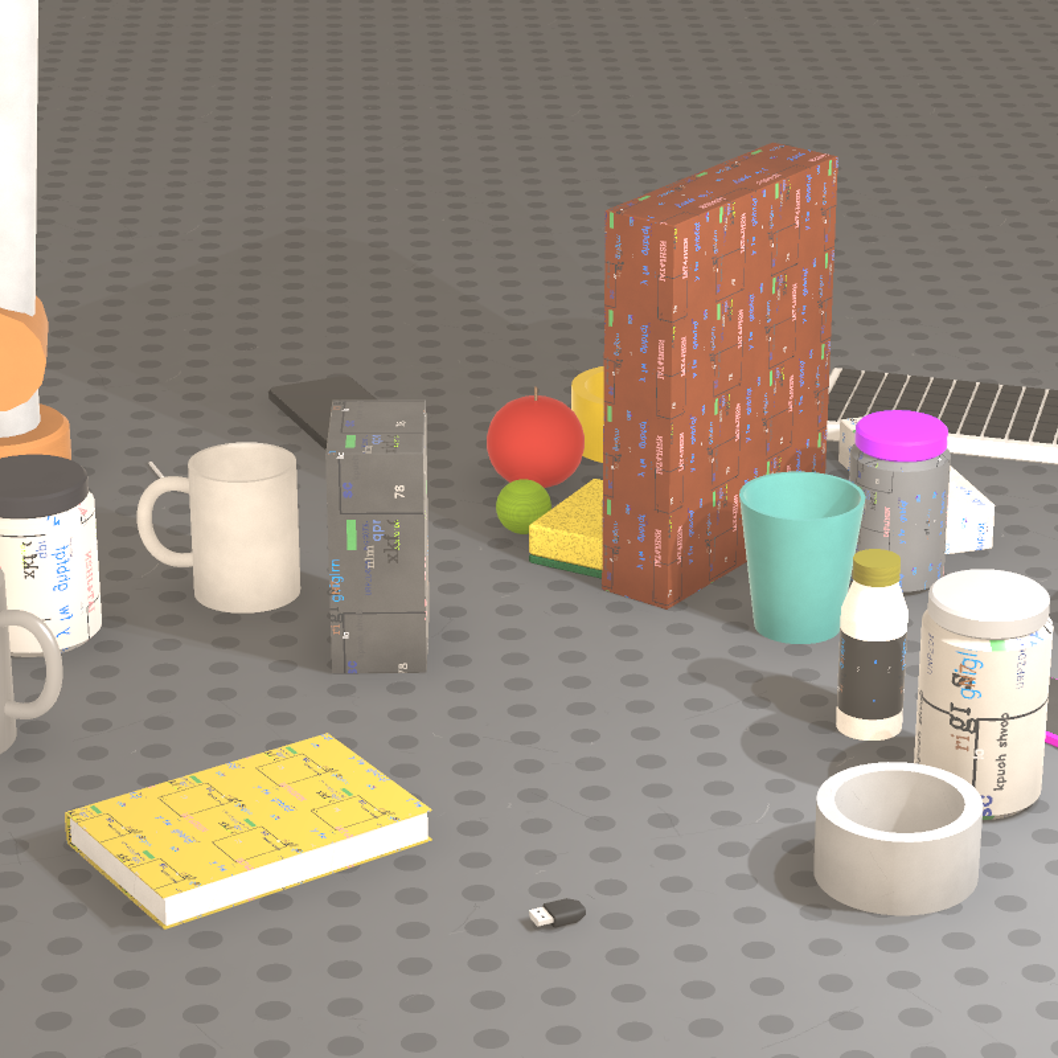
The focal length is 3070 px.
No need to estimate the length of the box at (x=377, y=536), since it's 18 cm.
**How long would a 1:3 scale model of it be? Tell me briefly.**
That comes to 6 cm.

